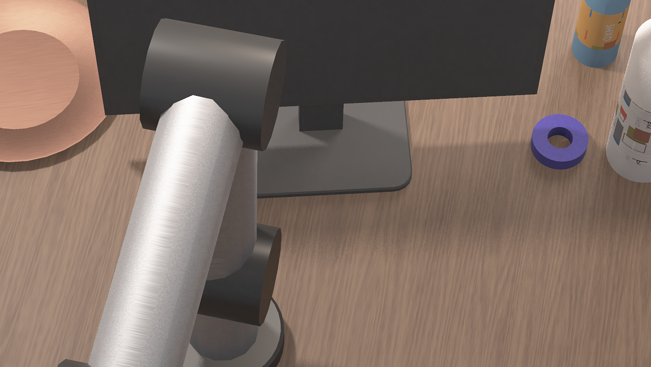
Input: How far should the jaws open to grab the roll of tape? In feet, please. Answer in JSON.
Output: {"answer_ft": 0.2}
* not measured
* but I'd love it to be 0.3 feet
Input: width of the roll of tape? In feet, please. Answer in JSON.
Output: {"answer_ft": 0.2}
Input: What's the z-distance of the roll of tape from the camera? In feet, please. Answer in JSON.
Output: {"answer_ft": 7.7}
